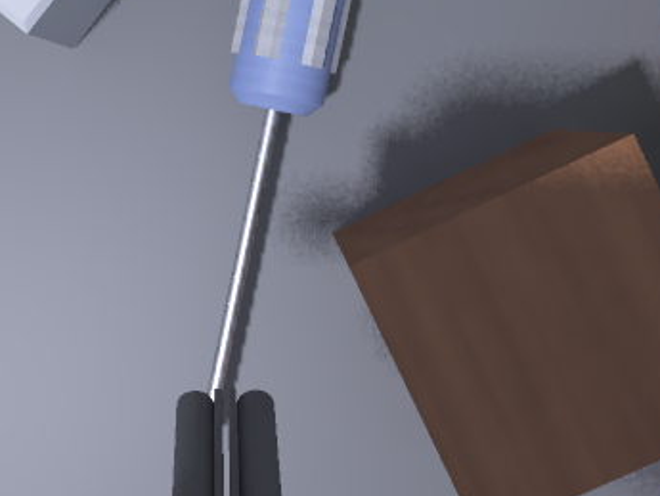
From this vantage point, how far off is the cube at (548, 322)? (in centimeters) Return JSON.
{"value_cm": 18.6}
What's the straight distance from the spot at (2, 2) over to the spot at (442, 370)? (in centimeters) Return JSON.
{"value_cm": 10}
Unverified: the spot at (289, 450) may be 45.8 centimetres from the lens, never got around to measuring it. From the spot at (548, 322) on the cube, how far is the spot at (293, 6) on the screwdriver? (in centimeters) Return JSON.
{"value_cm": 7.8}
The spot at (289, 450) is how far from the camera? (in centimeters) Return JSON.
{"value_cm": 24}
